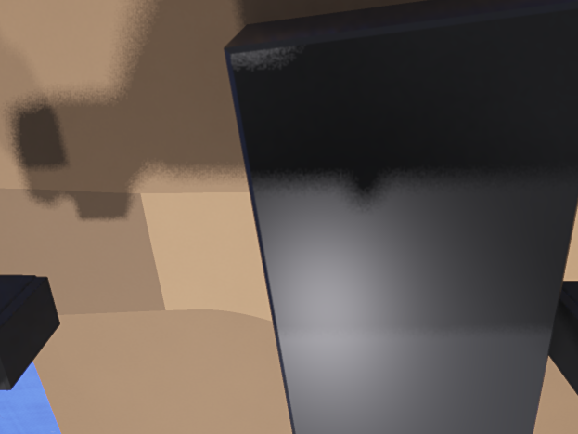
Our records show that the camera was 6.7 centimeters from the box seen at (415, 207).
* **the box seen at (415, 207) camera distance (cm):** 6.7
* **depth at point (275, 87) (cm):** 5.9
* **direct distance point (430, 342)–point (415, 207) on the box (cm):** 2.7
